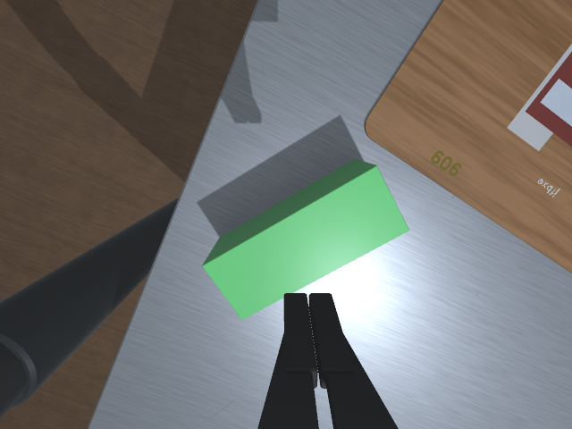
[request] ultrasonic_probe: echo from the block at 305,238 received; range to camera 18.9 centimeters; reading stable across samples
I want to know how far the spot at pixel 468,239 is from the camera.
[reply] around 25.2 centimeters
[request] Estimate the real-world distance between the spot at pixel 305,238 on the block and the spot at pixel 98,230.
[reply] around 119.8 centimeters
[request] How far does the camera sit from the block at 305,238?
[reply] 18.9 centimeters
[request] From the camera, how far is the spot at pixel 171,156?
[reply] around 105.3 centimeters
